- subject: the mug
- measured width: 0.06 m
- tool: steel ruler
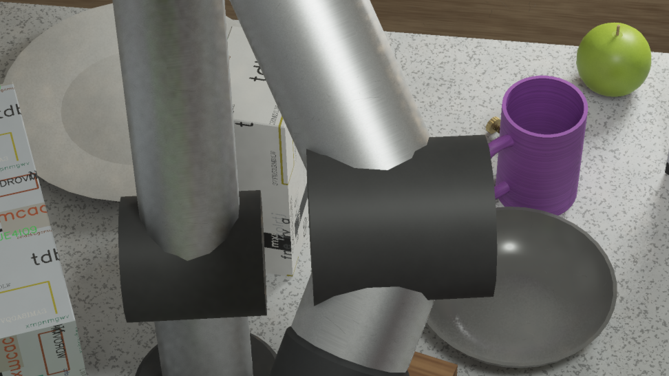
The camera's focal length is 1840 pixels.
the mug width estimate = 0.06 m
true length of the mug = 0.09 m
